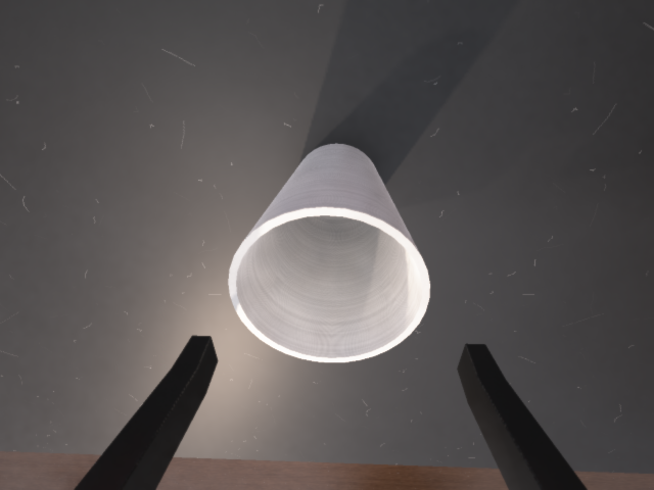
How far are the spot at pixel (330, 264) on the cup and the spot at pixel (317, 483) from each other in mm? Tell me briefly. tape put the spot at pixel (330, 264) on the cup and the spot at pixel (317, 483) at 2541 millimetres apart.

Straight line: 2541 millimetres.

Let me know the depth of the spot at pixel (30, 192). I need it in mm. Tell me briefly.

The depth is 280 millimetres.

